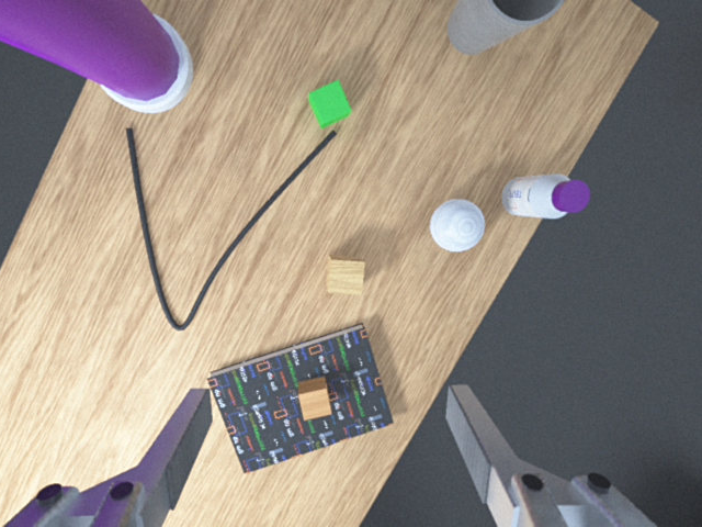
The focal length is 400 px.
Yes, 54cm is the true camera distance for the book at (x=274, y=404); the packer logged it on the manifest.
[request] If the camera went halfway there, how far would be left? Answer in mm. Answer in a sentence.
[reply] It works out to 270 mm.
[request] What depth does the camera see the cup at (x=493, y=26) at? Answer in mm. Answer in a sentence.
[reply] The depth is 416 mm.
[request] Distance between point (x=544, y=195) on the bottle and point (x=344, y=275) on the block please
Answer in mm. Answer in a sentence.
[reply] I get 249 mm.
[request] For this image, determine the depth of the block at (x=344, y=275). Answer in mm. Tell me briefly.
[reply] Depth: 501 mm.
